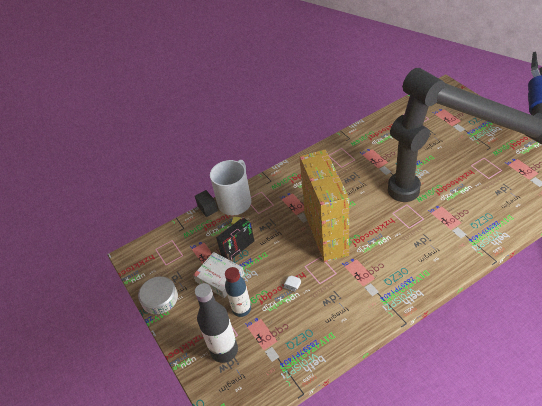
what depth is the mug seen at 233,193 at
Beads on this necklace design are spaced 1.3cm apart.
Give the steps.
True span ~ 8.5 cm
Edge pixels: (214, 190), (248, 184)
Apparent span = sqrt((248 - 214)**2 + (190 - 184)**2) = 35 px
Focal length ~ 560 px
Depth = focal length * true span / apparent span = 560 * 8.5 / 35 = 136.0 cm
